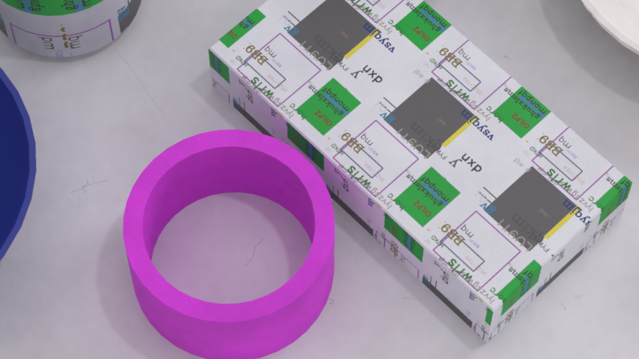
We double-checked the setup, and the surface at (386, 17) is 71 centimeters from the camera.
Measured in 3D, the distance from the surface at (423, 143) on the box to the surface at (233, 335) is 9.3 centimeters.
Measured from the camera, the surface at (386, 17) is 71 centimeters away.
